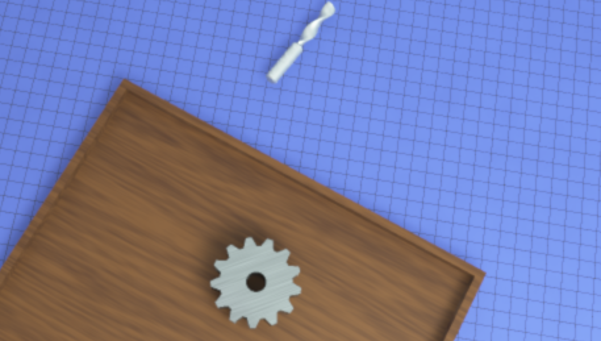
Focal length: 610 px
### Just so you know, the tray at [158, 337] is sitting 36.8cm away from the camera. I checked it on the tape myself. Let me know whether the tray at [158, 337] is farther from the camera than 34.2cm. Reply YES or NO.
YES

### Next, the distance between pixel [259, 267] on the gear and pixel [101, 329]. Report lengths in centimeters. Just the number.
10.7

